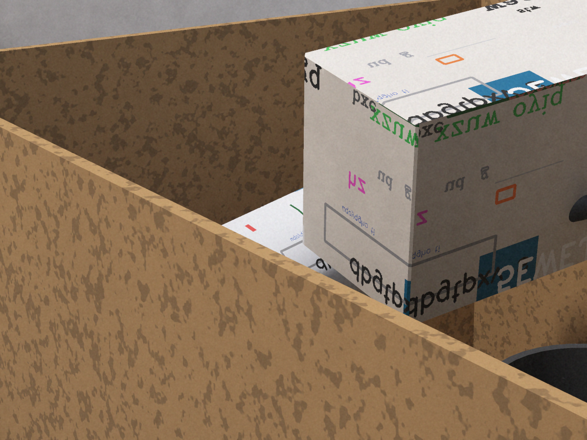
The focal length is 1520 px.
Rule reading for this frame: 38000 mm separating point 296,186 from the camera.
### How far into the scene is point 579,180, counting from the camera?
523 mm

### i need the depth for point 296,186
It looks closer to 698 mm, so I'd double-check that 38000 mm.

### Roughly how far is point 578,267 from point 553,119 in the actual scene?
214 mm

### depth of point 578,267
703 mm

